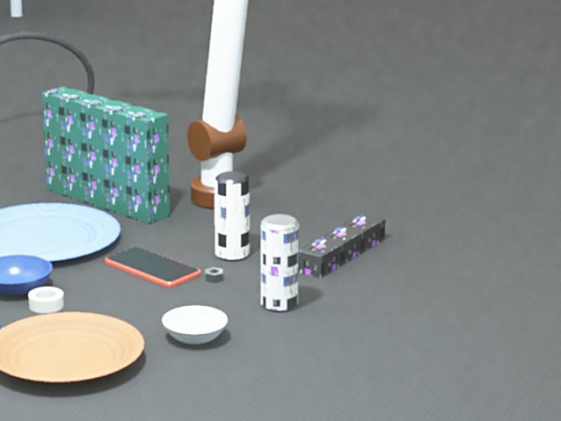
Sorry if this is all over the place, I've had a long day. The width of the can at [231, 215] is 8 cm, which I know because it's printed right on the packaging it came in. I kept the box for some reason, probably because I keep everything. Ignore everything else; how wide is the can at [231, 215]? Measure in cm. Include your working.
Physical size ≈ 8.0 cm (as stated)
No estimate is needed, so the answer is 8.0 cm.
